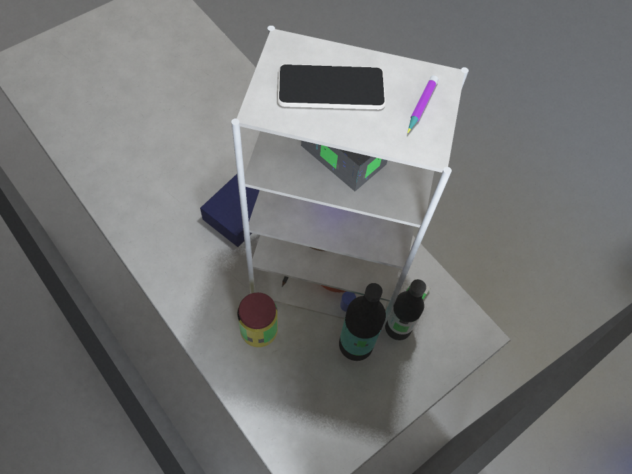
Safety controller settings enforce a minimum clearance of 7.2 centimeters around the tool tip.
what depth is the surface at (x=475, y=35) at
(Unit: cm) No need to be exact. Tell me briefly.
Roughly 294 centimeters from the viewpoint.
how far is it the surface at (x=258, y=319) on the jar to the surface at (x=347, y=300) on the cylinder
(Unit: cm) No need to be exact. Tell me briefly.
I'd say 21 centimeters.
